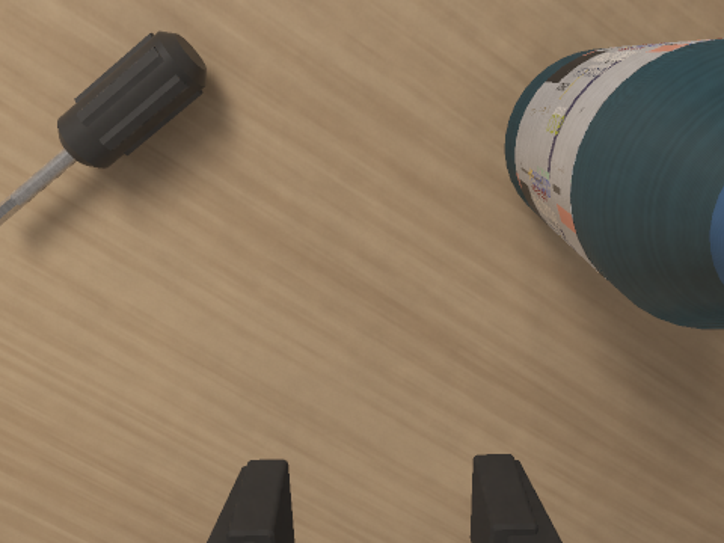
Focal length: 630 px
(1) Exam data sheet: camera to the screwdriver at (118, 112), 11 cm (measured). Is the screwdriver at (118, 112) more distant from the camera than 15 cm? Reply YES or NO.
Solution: NO
